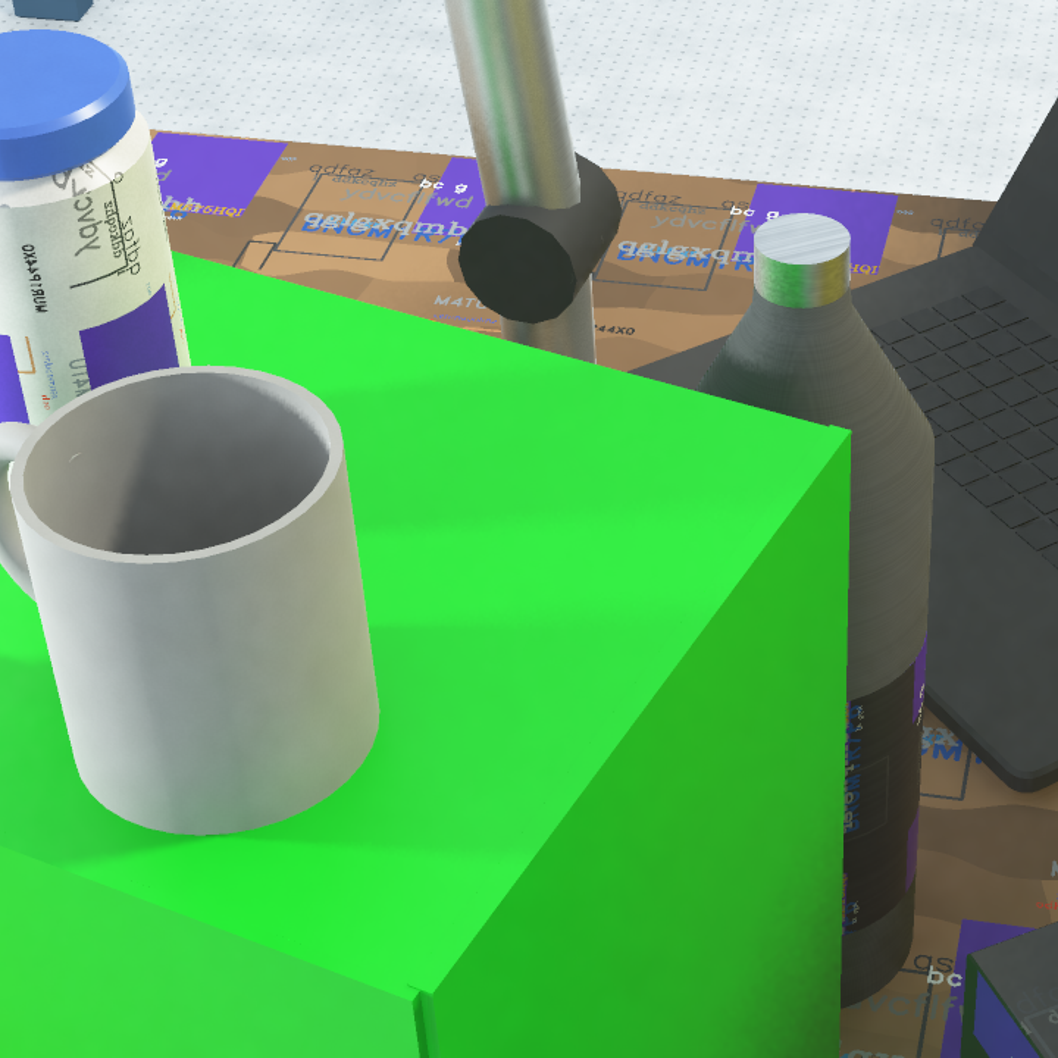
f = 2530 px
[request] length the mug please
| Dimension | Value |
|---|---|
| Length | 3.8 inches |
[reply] 3.8 inches
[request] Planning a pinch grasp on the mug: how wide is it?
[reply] 2.5 inches
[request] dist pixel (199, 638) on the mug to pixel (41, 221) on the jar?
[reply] 4.3 inches
